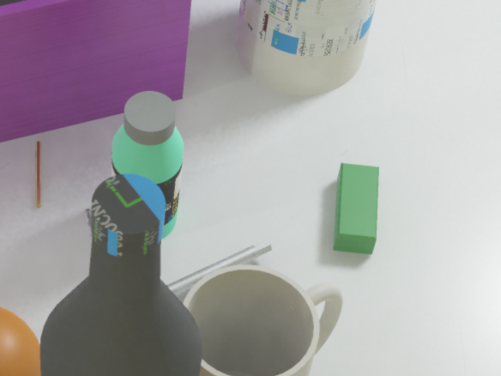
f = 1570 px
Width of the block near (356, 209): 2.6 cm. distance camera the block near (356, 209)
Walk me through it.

Real size ≈ 2.6 cm (as stated)
Edge pixels: (335, 207), (376, 209)
Size in pixels = √((376 - 335)² + (209 - 207)²) = 41 px
Distance from the camera = focal length × real size / size in pixels = 1570 × 2.6 / 41 = 99.6 cm
